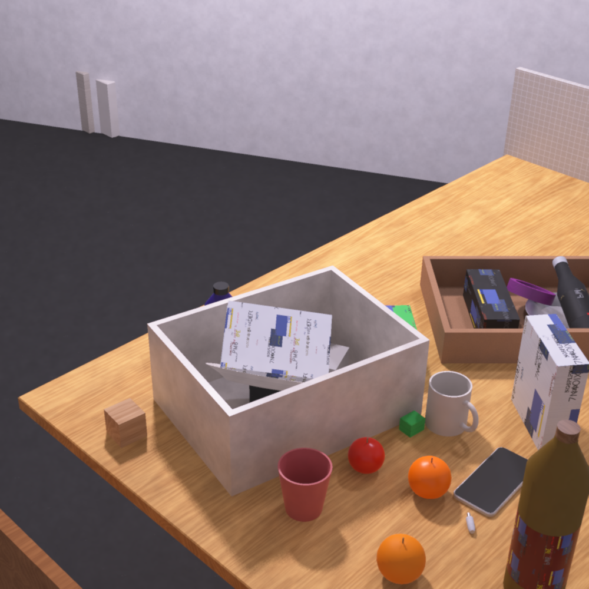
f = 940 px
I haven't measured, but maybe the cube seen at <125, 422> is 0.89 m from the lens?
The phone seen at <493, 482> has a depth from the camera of 1.58 m.
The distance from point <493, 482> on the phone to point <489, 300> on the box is 0.48 m.
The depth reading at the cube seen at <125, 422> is 1.63 m.
